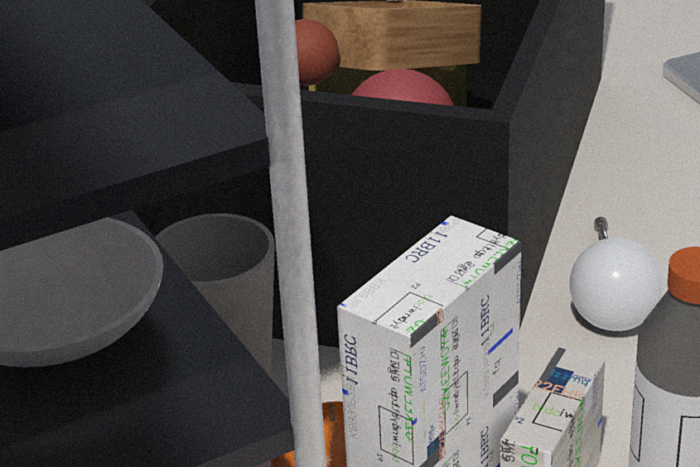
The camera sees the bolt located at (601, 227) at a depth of 39.4 inches.
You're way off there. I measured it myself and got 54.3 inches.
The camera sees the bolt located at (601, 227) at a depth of 54.3 inches.
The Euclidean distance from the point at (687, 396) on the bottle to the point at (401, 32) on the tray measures 18.3 inches.
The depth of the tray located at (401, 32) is 51.9 inches.
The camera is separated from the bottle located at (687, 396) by 39.5 inches.
